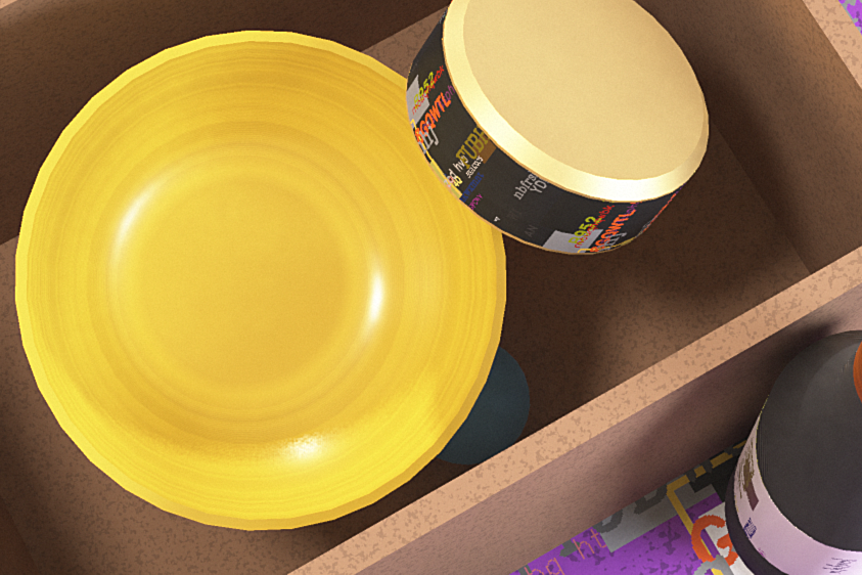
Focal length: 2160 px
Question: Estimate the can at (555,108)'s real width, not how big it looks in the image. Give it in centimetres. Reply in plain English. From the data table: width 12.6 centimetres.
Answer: The span of the can at (555,108) from edge to edge is 12.6 centimetres.

